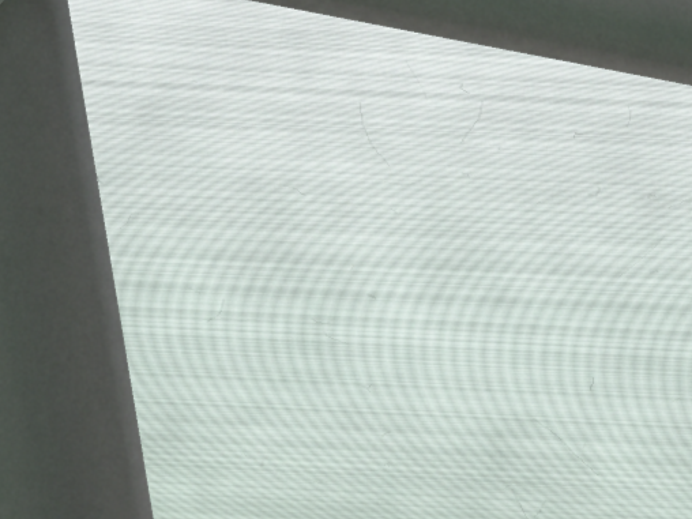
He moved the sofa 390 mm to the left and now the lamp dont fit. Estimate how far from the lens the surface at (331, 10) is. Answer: The distance between the lens and the surface at (331, 10) is 1075 mm.
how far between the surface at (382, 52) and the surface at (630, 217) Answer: Between the surface at (382, 52) and the surface at (630, 217), the distance is 146 mm.
